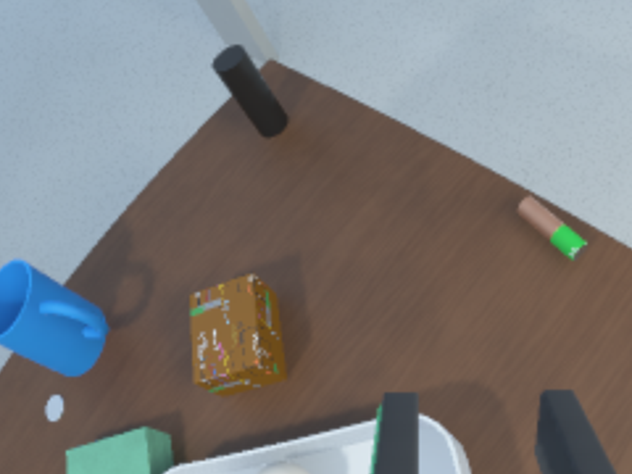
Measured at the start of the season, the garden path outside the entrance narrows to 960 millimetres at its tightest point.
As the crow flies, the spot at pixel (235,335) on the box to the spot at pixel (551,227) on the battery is 207 millimetres.
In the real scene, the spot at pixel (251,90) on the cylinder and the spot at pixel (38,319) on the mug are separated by 236 millimetres, point to point.
